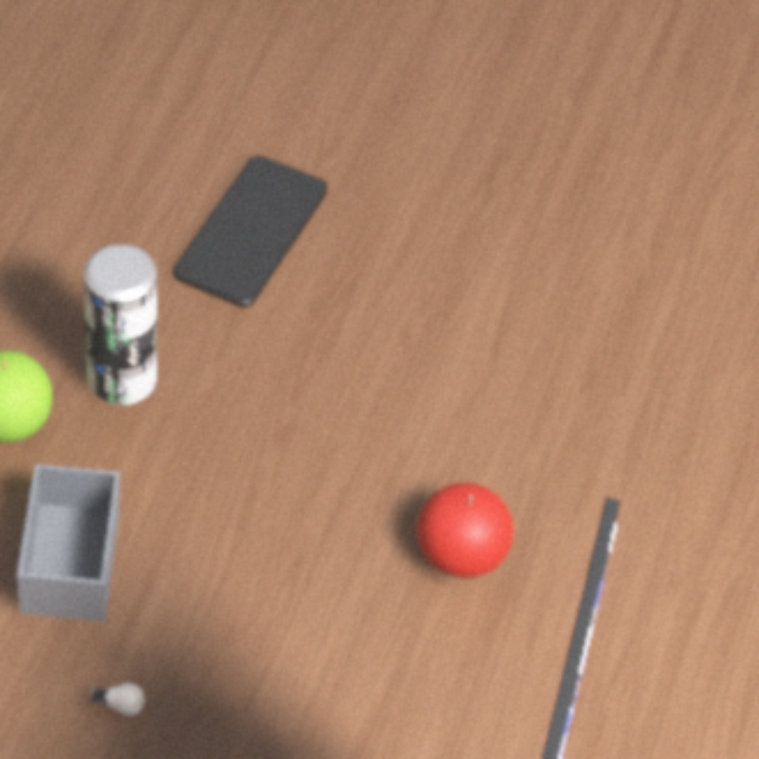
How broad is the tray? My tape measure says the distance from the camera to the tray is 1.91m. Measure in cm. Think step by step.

Depth = 191.0 cm (given)
Edge pixels: (23, 536), (114, 548)
Size in the image = sqrt((114 - 23)**2 + (548 - 536)**2) = 92 px
Focal length ~ 2620 px
Real size = depth * size in the image / focal length = 191.0 * 92 / 2620 = 6.7 cm
